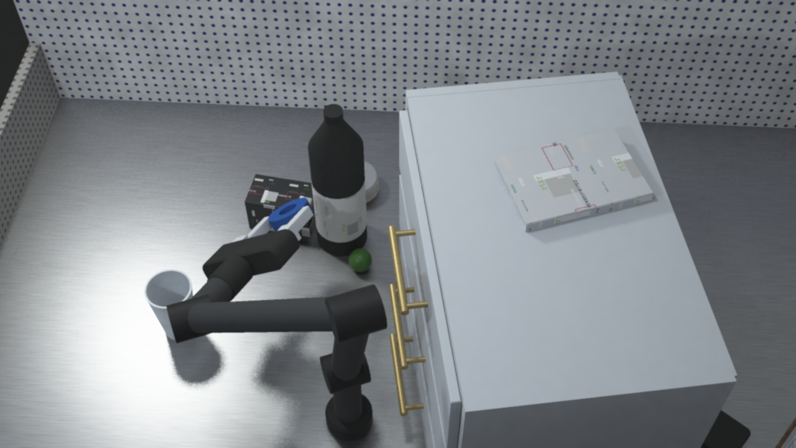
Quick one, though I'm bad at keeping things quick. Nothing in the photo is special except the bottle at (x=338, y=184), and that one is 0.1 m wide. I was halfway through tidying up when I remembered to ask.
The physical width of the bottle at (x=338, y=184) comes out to 0.1 m.
